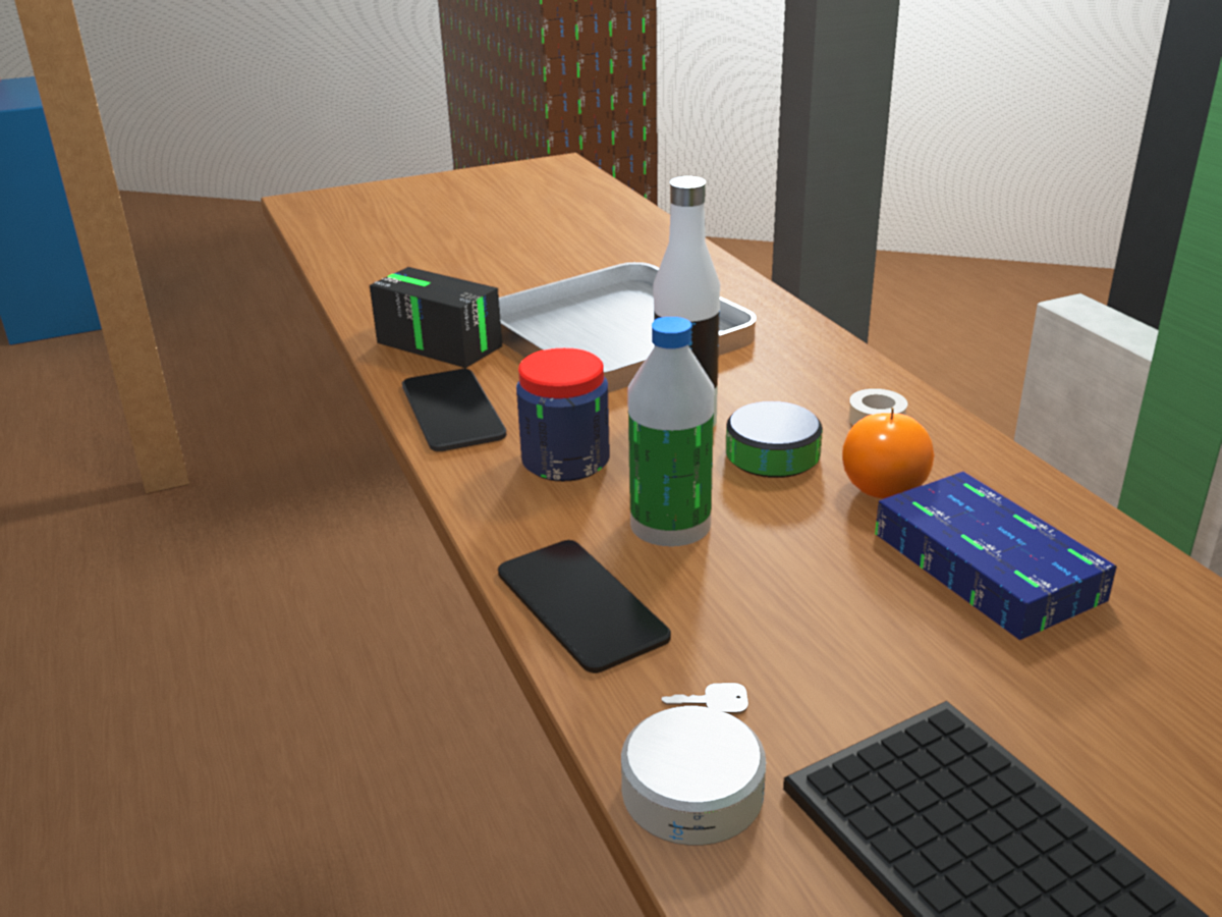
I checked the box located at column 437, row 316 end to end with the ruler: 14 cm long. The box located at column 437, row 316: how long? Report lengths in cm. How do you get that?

True size ≈ 14.0 cm, as given
Answer: 14.0 cm
